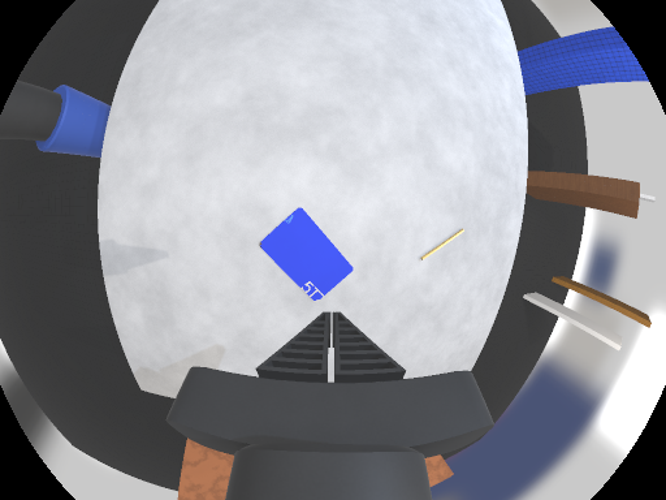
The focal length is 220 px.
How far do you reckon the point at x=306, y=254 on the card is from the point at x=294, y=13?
I'd say 275 millimeters.
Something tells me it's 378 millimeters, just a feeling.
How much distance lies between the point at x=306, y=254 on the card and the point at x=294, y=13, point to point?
Approximately 275 millimeters.
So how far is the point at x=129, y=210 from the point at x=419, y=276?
Close to 338 millimeters.
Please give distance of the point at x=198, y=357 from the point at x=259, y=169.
Around 226 millimeters.
